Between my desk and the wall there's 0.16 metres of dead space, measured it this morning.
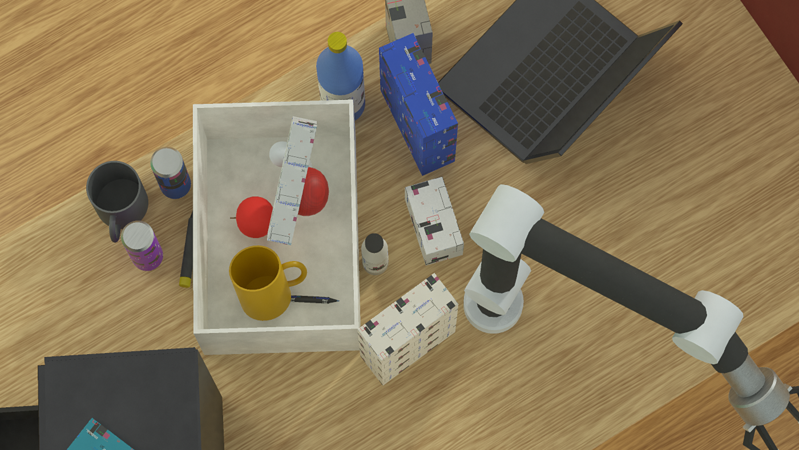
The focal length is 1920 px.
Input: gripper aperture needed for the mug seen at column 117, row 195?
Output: about 0.09 metres
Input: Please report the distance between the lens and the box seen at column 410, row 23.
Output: about 3.18 metres
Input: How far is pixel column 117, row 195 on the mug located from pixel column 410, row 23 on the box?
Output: about 0.58 metres
